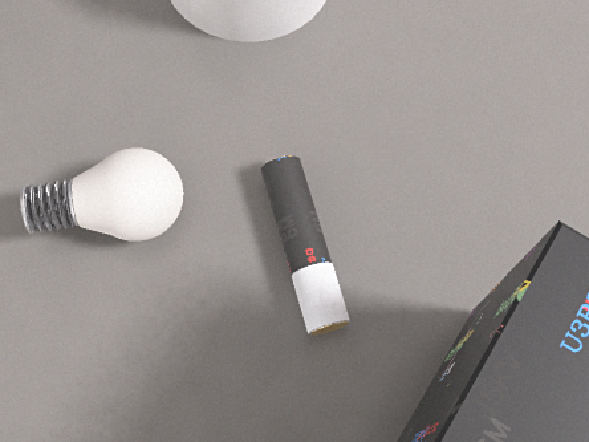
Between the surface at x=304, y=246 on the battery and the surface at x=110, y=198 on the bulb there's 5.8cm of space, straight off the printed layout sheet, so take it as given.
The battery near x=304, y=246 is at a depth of 27.8cm.
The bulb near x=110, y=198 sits 26.9cm from the camera.
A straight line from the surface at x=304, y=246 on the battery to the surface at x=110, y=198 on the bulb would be 5.8cm long.
